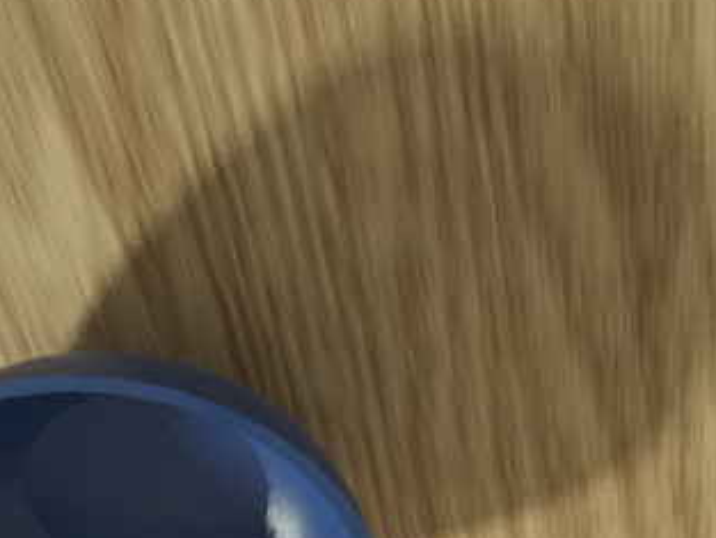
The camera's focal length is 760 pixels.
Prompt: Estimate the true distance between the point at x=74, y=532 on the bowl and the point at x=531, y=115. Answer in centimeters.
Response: Measured point to point, the point at x=74, y=532 on the bowl and the point at x=531, y=115 are 13.6 centimeters apart.

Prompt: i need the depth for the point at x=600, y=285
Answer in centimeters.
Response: The camera is separated from the point at x=600, y=285 by 15.4 centimeters.

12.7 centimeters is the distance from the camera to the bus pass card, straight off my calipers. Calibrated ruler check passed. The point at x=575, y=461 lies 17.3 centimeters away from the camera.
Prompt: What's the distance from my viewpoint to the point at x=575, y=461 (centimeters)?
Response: Measured from the camera, the point at x=575, y=461 is 17.3 centimeters away.

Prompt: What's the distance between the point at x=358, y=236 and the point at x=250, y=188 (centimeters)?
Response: The vector from the point at x=358, y=236 to the point at x=250, y=188 has a length of 2.3 centimeters.

